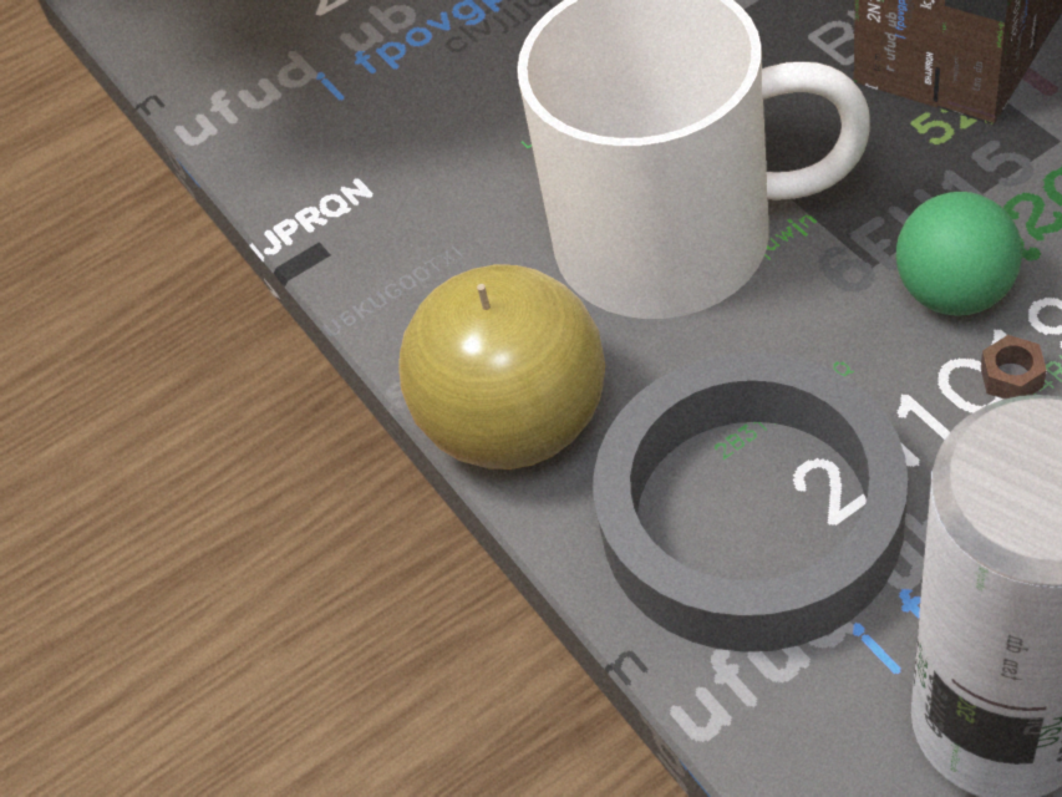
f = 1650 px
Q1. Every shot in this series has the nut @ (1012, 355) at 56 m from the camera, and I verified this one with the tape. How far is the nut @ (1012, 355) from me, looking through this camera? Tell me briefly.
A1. That 56 m doesn't fit this picture. I'd estimate 56.5 centimeters.

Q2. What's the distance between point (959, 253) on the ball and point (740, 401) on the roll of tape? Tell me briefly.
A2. Approximately 8.8 centimeters.

